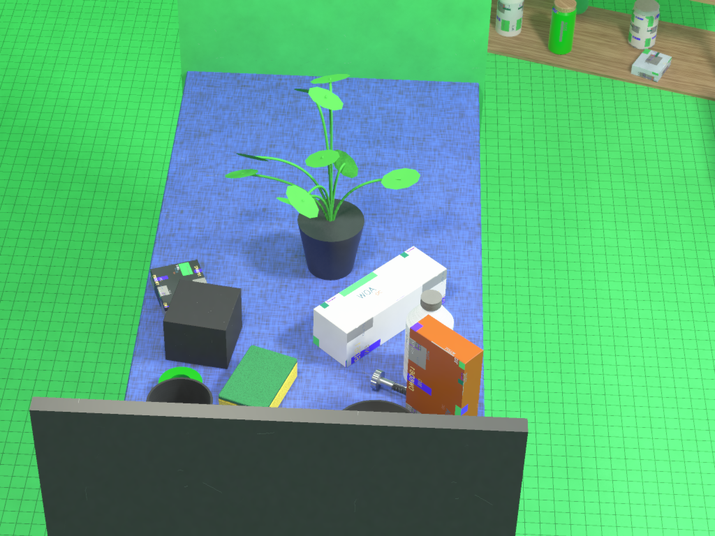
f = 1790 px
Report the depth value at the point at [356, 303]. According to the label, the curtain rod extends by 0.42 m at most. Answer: 2.59 m, roughly.
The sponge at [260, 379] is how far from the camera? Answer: Maybe 2.52 m.
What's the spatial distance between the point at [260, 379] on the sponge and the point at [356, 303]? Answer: ~0.18 m
